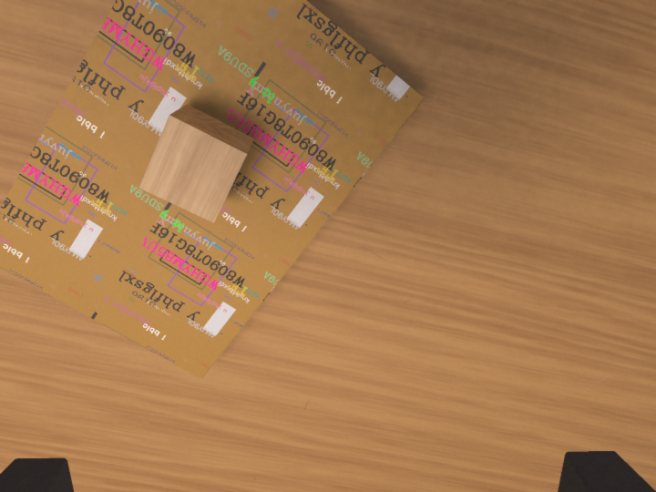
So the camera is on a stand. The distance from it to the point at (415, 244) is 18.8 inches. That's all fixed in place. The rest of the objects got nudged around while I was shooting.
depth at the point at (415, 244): 18.8 inches
